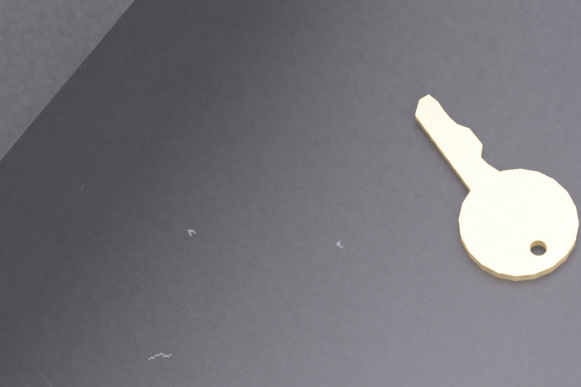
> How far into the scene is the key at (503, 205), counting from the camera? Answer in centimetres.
29.8 cm
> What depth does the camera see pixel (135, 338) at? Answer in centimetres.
30.1 cm
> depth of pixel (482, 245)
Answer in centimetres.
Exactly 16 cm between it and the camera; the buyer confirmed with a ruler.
16 cm
